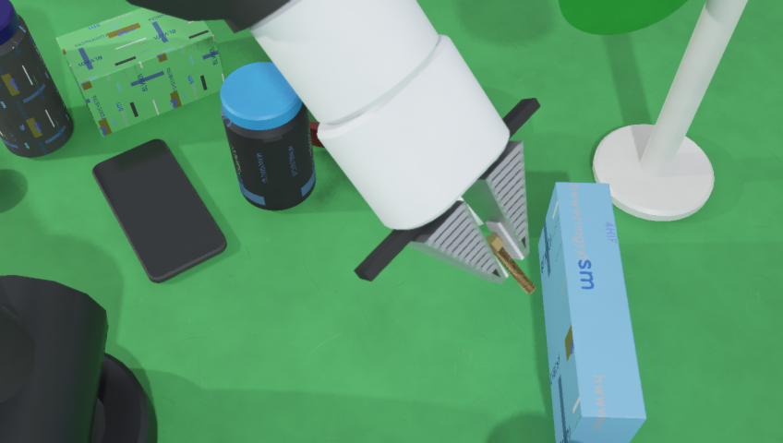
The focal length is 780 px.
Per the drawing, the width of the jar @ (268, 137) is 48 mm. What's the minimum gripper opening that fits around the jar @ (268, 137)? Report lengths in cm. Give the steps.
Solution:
Actual size ≈ 4.8 cm, as given
There's nothing to calculate: the width is 4.8 cm.
